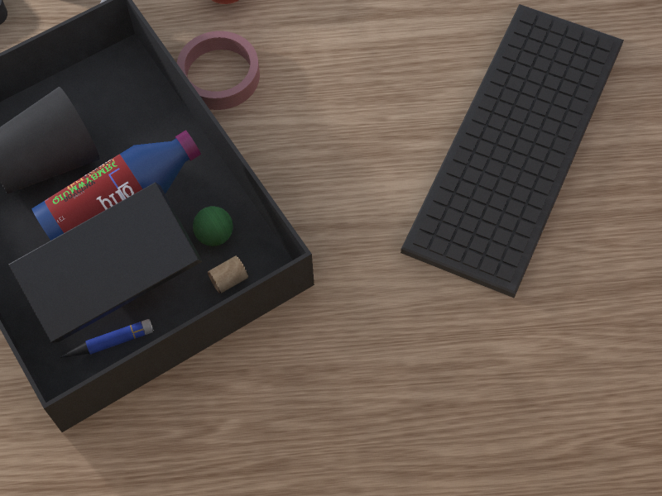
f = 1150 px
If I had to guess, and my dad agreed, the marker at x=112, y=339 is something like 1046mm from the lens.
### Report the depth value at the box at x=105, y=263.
Around 1126mm.

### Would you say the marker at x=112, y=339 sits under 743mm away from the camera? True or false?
False.

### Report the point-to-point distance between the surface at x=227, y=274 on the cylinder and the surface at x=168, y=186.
Around 111mm.

